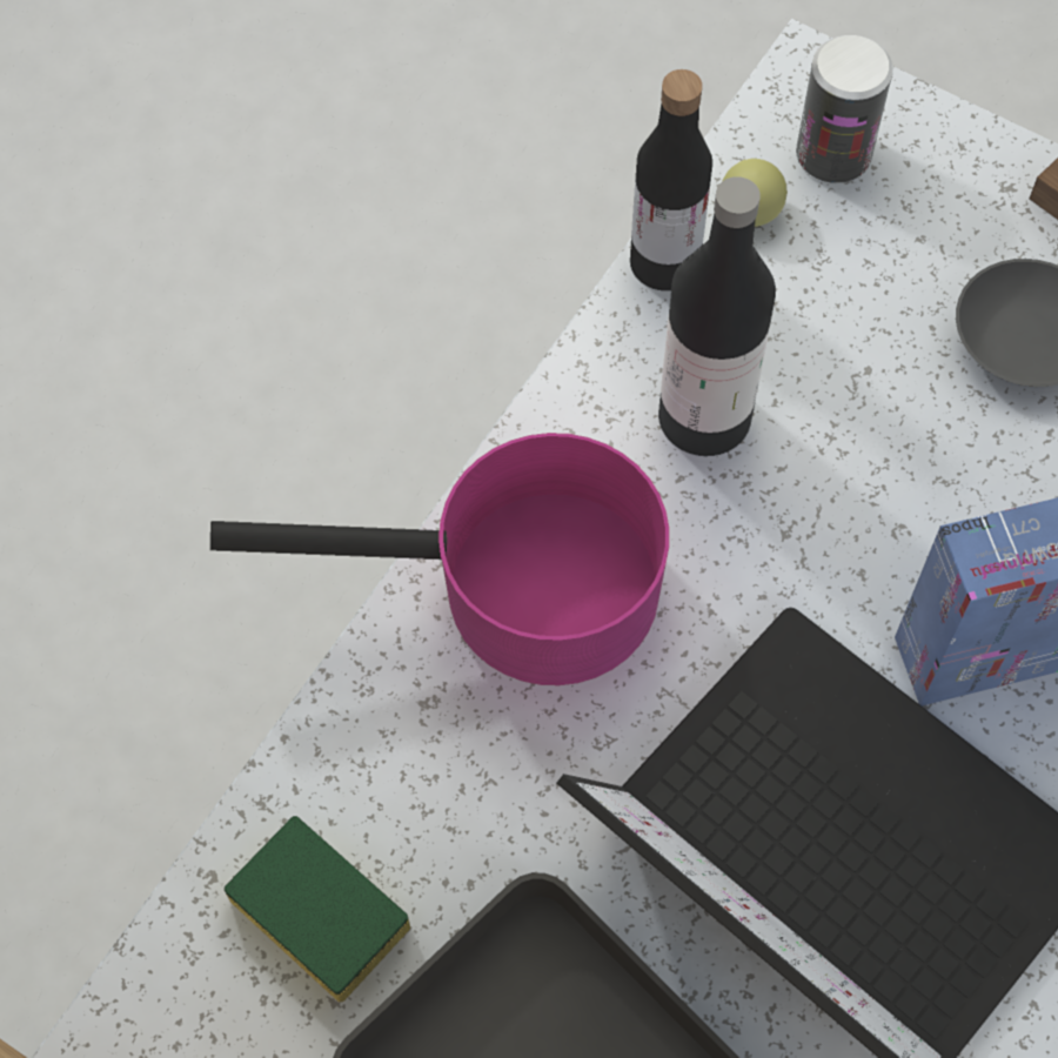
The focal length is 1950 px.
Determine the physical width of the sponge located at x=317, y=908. 0.08 meters
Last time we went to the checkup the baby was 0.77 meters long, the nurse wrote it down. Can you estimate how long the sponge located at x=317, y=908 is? 0.12 meters
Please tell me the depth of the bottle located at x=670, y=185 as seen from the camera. 1.51 meters
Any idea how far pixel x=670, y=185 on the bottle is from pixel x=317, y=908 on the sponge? 0.61 meters
